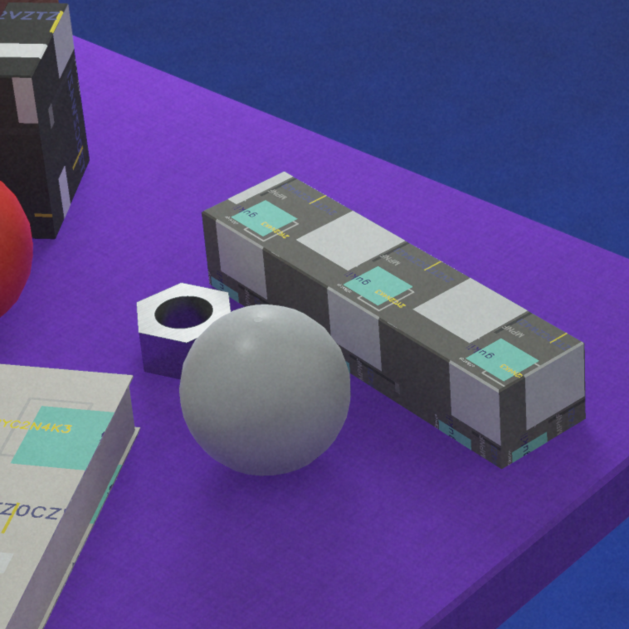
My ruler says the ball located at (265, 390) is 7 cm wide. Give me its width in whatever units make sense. 7 cm
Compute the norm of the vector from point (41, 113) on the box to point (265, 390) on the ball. 24 cm
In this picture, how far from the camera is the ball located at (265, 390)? 104 cm
